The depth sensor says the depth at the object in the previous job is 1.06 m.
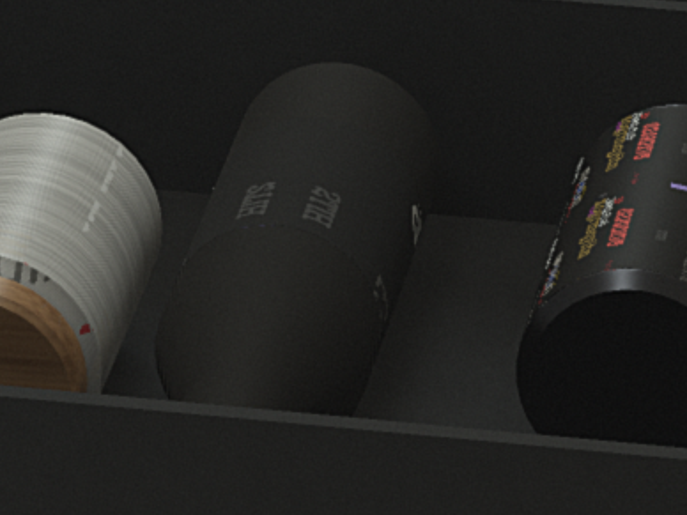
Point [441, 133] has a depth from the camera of 2.6 m.
